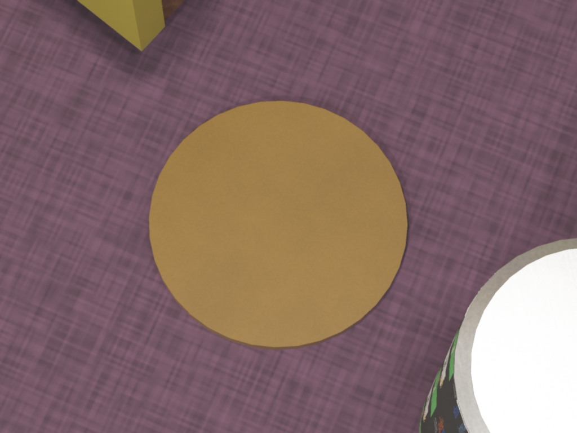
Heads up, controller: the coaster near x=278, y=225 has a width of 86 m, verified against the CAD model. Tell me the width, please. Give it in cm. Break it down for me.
86 m can't be right, so I'll go by the picture.
Distance from the camera ~ 53.8 cm
Edges: (149, 225), (407, 225)
Span in pixels = 407 - 149 = 258 px
Focal length ~ 1610 px
Physical span = distance from the camera * span in pixels / focal length = 53.8 * 258 / 1610 = 8.6 cm
